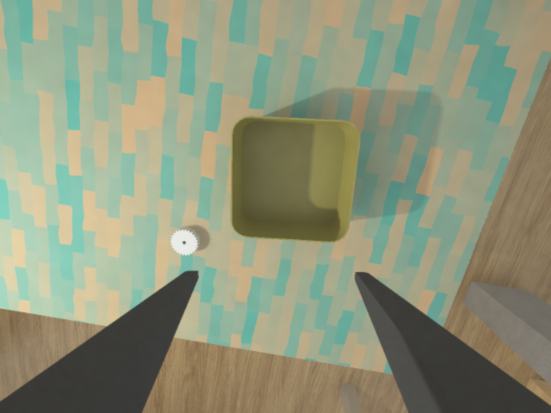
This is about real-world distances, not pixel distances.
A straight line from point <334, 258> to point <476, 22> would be 0.447 m long.
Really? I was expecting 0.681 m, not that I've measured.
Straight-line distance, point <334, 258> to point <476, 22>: 0.447 m.
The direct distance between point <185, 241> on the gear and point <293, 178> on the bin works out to 0.236 m.
